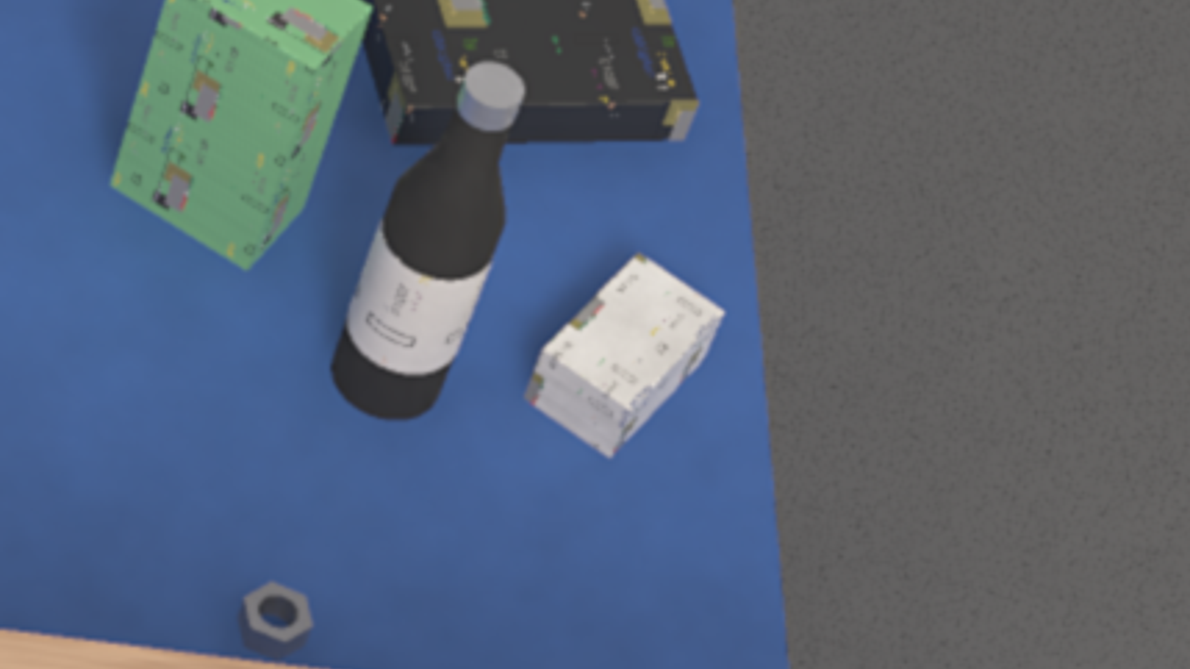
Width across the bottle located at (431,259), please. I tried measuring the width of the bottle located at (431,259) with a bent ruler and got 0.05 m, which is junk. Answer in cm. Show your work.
Distance from the camera ≈ 273.0 cm
Edge pixels: (381, 220), (490, 260)
Apparent size = √((490 - 381)² + (260 - 220)²) = 116 px
Focal length ≈ 5400 px
Actual size = distance from the camera × apparent size / focal length = 273.0 × 116 / 5400 = 5.9 cm
